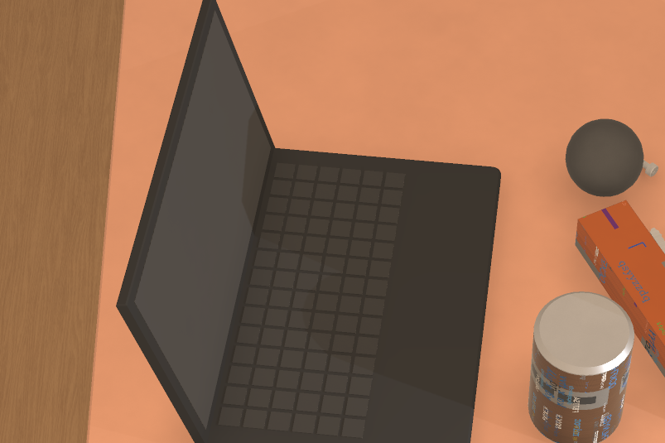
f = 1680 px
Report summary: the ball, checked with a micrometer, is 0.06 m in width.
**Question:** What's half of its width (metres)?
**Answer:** Going by the figure you gave, it's 0.03 m.

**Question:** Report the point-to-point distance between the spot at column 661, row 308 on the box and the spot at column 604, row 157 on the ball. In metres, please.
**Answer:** It comes to 0.13 m.

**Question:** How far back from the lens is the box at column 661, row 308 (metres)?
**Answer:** That's 1.23 m.

